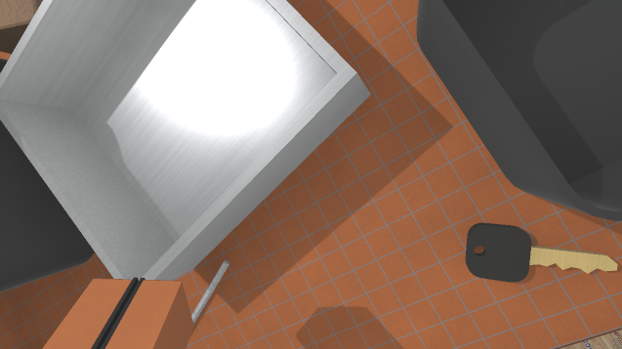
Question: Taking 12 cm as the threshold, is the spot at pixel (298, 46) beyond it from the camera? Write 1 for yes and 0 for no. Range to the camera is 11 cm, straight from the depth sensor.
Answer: 0

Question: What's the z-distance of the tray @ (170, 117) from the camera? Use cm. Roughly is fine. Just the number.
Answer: 13

